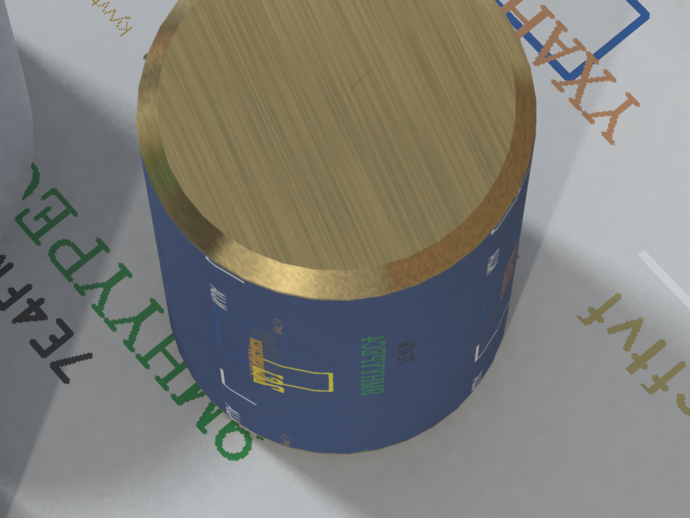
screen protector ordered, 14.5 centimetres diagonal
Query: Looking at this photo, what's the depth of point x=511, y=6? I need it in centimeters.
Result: 68.3
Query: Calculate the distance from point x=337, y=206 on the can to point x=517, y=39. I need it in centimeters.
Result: 4.8
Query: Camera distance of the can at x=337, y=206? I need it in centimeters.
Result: 54.9
